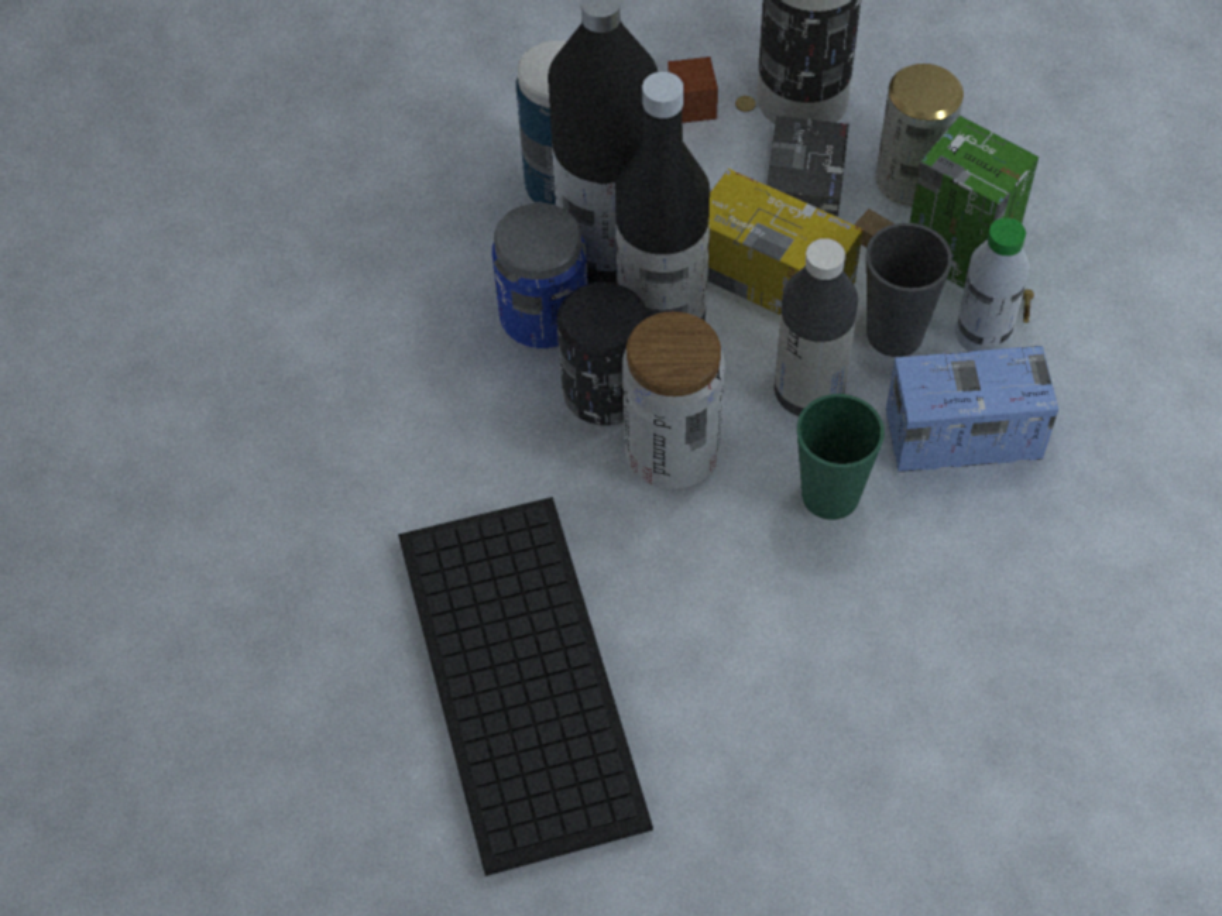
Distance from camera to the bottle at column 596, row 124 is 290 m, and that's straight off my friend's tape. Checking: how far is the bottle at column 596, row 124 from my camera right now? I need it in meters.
Roughly 1.51 m. The 290 m figure must have the wrong number or unit.
